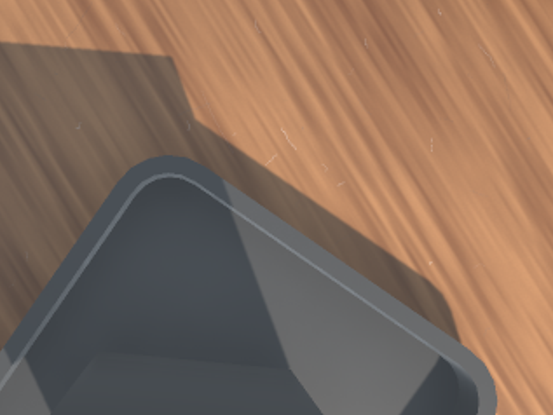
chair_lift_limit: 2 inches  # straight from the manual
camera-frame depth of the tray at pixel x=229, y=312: 9 inches
